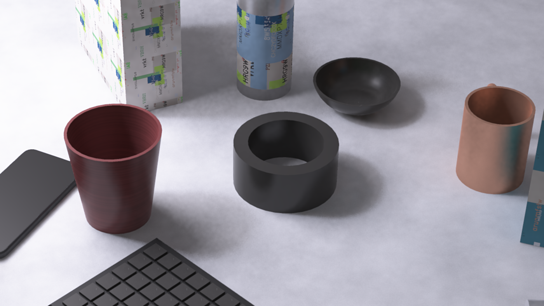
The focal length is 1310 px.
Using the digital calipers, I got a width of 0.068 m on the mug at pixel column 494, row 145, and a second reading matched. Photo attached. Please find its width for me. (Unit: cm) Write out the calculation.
Physical size = 6.8 cm, as given
There's nothing to calculate: the width is 6.8 cm.
